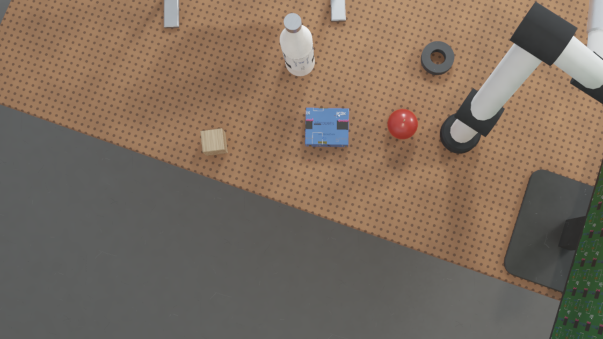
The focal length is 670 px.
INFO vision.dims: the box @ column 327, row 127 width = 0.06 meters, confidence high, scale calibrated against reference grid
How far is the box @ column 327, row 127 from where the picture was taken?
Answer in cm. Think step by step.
True size ≈ 6.0 cm (your figure)
Edge pixels: (305, 127), (348, 127)
Size in pixels = 348 - 305 = 43 px
Distance = focal length × true size / size in pixels = 670 × 6.0 / 43 = 93.5 cm
